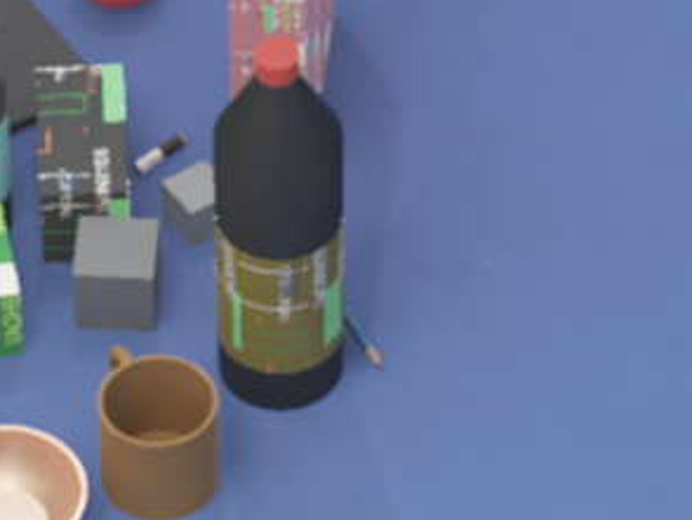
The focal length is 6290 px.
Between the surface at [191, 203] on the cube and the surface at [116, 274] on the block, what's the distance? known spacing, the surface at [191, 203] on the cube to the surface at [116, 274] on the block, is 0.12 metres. 0.12 metres
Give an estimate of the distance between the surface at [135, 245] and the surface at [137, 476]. roughly 0.24 metres
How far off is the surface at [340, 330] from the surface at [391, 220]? roughly 0.2 metres
